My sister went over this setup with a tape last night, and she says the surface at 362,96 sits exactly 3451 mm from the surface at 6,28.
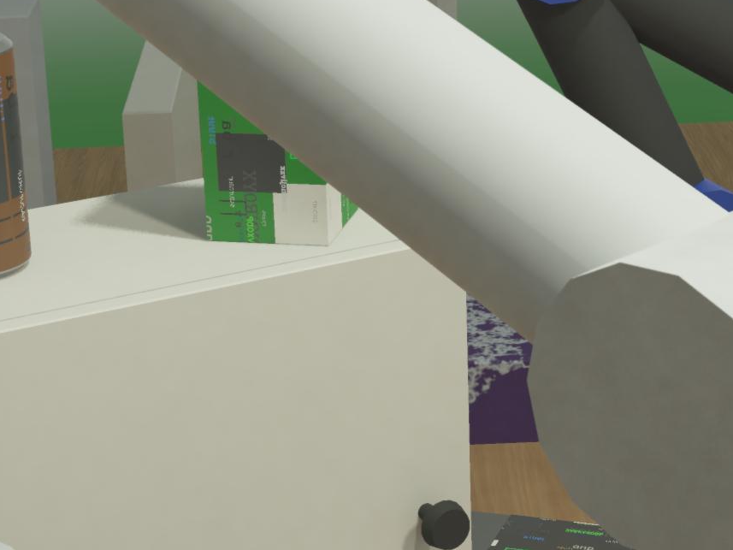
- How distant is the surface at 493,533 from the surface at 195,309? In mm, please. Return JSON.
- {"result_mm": 494}
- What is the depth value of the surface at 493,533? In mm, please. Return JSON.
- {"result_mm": 1556}
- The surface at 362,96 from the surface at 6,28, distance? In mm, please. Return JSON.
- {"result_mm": 3451}
